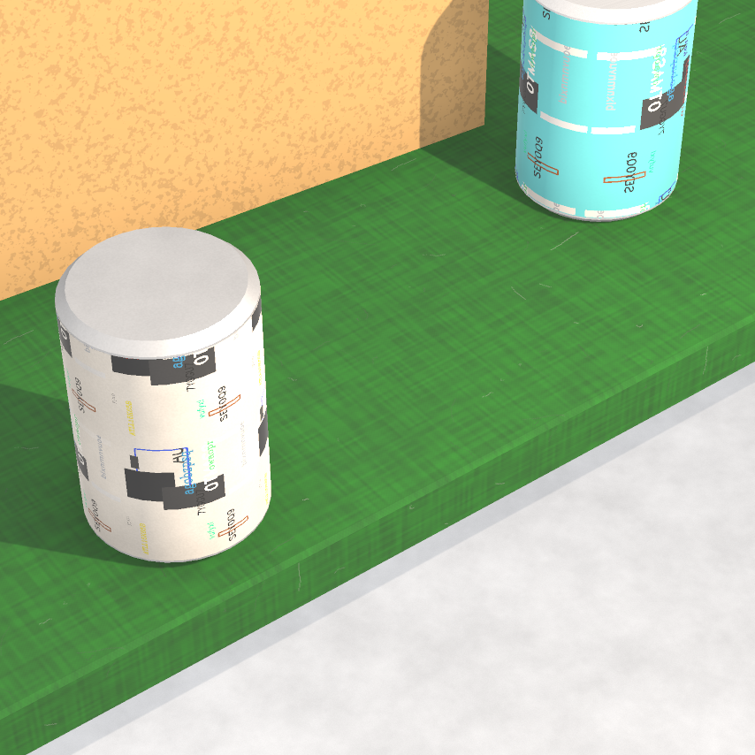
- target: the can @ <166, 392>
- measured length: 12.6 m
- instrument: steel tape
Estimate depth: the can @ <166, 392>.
70.1 centimeters
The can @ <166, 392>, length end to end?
That 12.6 m doesn't fit this picture. I'd estimate 12.6 centimeters.
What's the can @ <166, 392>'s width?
7.2 centimeters
